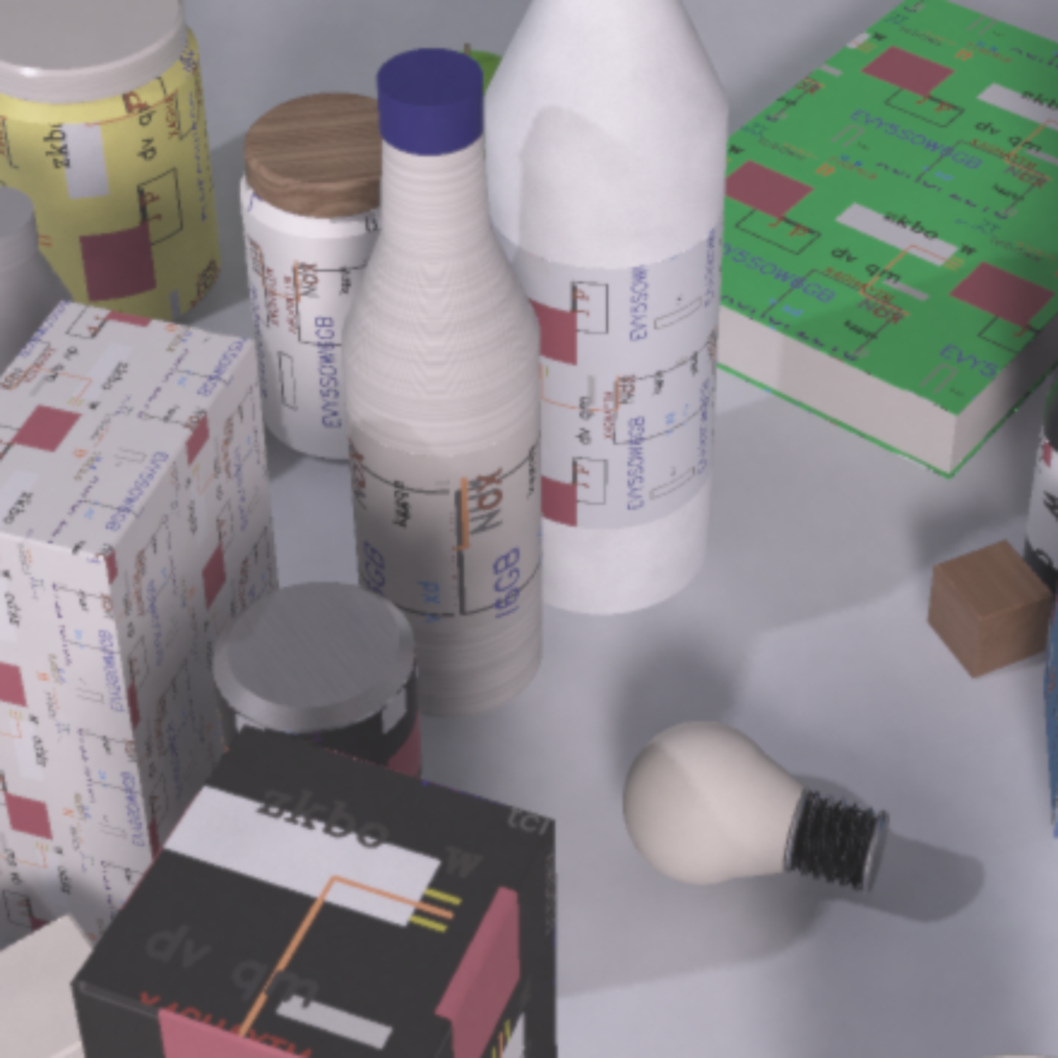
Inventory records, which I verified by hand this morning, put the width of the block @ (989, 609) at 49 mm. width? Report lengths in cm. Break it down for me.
True size = 4.9 cm (as stated)
Answer: 4.9 cm
